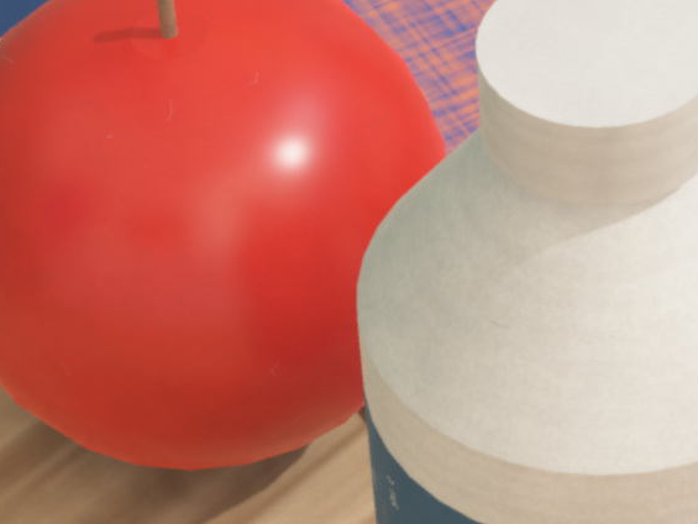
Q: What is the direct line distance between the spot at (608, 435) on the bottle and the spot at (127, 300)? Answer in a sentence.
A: A straight line from the spot at (608, 435) on the bottle to the spot at (127, 300) would be 4.3 inches long.
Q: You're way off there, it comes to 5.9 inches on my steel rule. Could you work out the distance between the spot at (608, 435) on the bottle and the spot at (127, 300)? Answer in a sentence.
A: From the spot at (608, 435) on the bottle to the spot at (127, 300) it is 5.9 inches.
